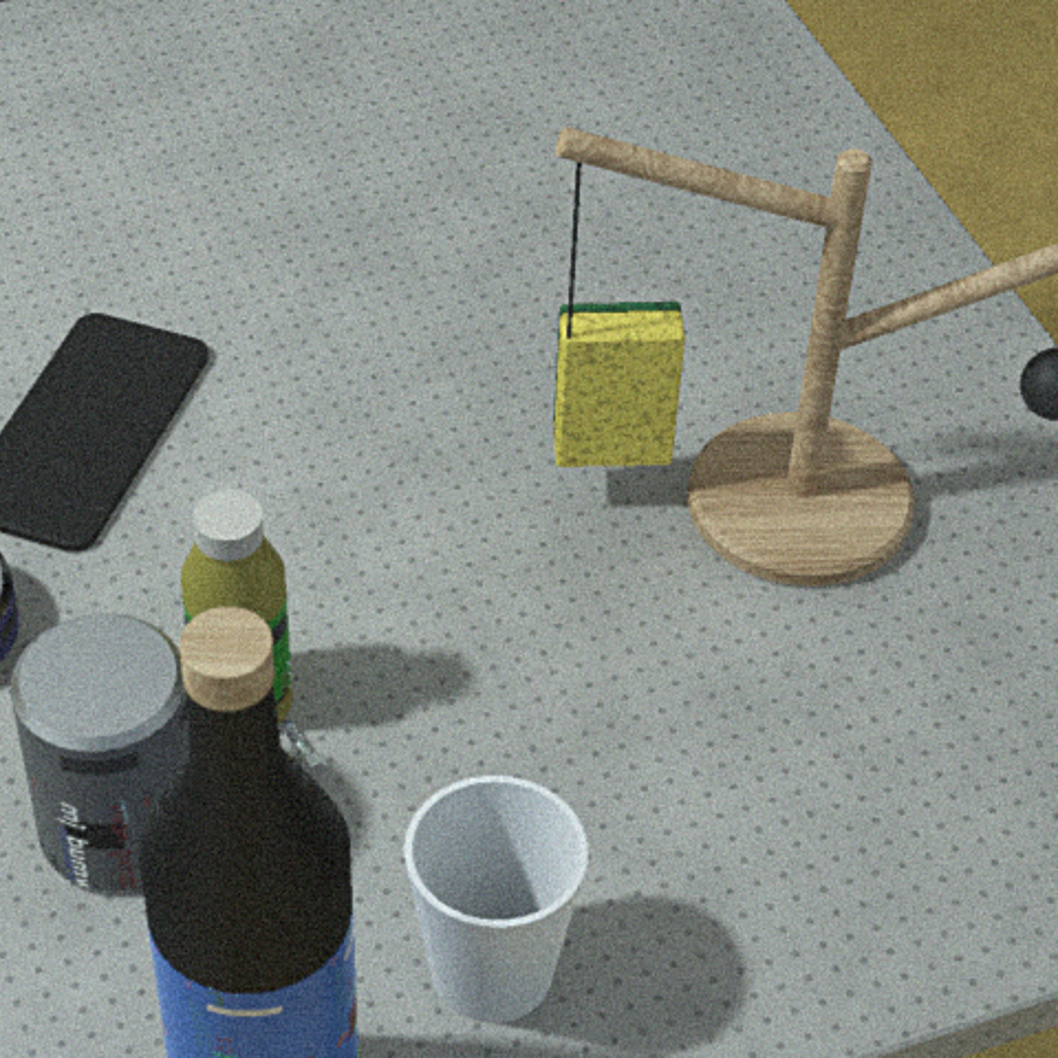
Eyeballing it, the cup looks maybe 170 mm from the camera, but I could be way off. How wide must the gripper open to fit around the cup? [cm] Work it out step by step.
Distance ≈ 101.7 cm
Endpoints: (420, 915), (581, 878)
Size in the image = √((581 - 420)² + (915 - 878)²) = 165 px
Focal length ≈ 2510 px
True size = distance × size in the image / focal length = 101.7 × 165 / 2510 = 6.7 cm
